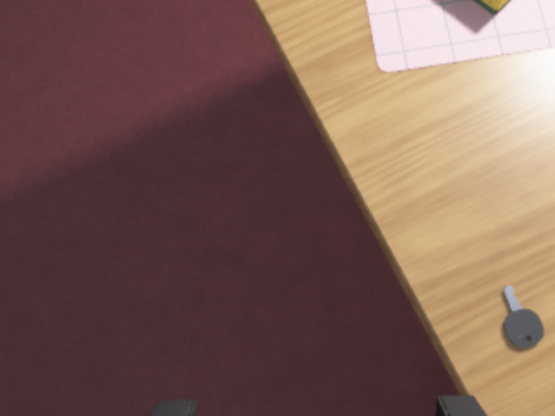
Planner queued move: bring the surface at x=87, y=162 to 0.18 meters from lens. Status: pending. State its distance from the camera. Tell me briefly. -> Depth: 1.46 meters.
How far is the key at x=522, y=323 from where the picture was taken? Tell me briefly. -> I'd estimate 0.38 meters.
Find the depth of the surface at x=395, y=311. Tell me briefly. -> About 1.25 meters.
